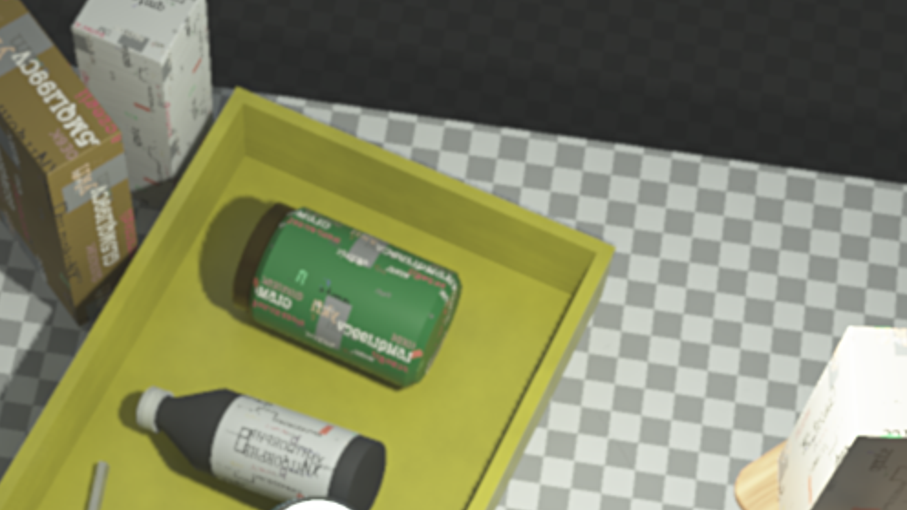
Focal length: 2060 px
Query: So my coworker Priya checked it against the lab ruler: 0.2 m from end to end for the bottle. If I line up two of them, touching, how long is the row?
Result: That would be 0.4 m.
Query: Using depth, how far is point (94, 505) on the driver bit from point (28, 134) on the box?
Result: Straight line: 0.3 m.
